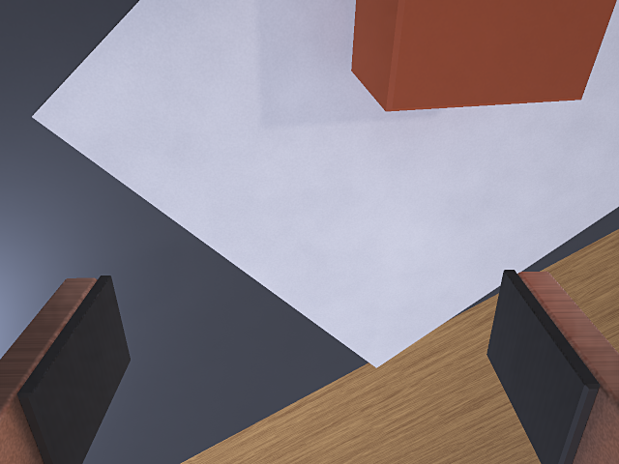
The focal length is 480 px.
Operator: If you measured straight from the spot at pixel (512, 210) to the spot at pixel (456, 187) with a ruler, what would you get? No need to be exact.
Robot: 3 centimeters
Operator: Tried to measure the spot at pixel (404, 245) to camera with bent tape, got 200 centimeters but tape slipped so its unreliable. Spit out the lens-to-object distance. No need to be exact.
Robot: 22 centimeters
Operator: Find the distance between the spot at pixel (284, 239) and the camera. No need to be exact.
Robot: 20 centimeters
